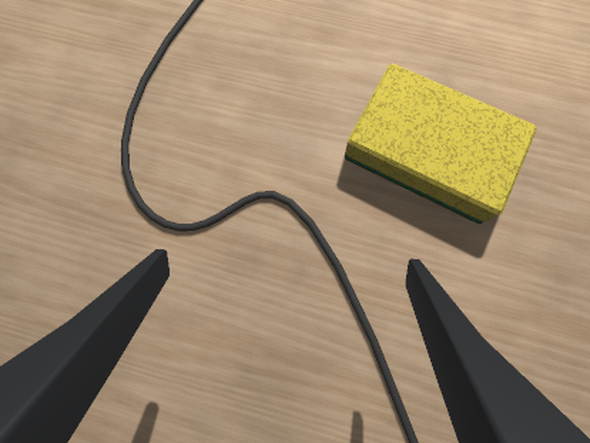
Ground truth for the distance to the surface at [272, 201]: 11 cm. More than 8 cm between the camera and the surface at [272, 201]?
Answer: yes
